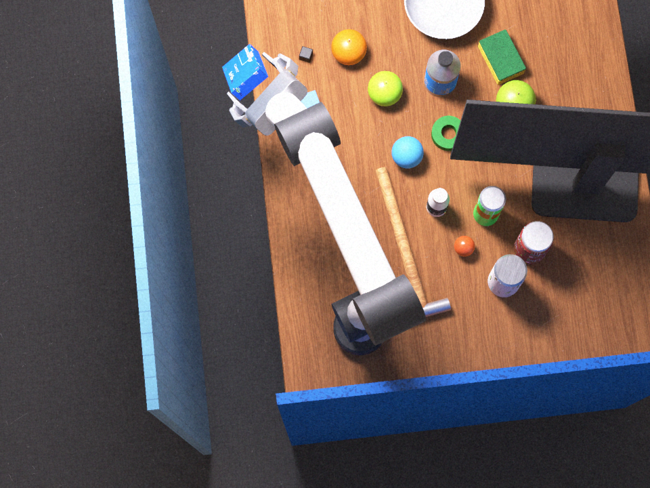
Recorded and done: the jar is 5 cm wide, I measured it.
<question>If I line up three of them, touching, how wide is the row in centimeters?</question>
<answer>15 cm.</answer>
